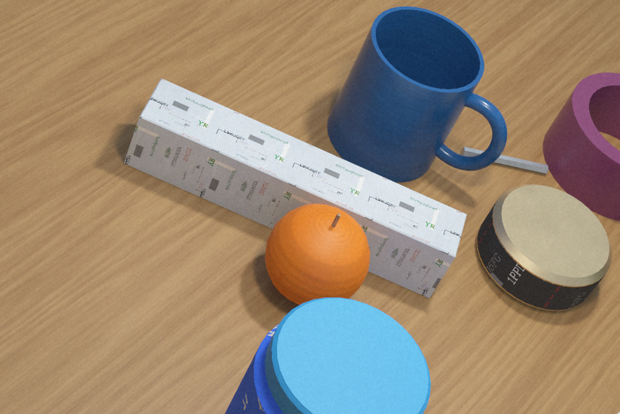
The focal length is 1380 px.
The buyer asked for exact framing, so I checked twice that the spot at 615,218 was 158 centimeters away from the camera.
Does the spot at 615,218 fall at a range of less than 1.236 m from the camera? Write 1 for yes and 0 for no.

0

